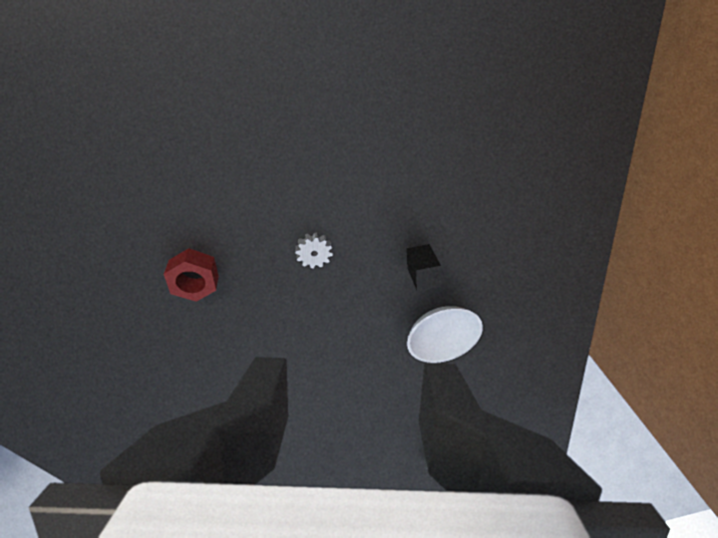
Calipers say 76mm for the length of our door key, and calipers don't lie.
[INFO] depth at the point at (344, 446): 591mm
